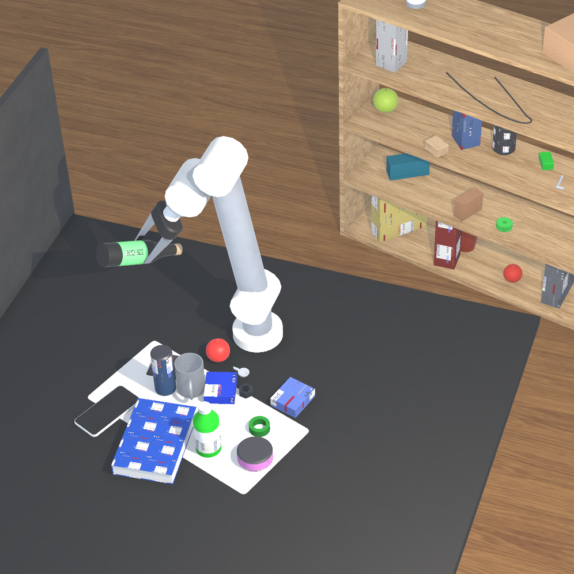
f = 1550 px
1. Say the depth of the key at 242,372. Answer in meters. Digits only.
3.87
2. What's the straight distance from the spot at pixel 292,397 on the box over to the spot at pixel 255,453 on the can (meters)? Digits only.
0.2
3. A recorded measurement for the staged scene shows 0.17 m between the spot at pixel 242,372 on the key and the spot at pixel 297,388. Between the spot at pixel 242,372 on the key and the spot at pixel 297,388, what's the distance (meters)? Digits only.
0.17
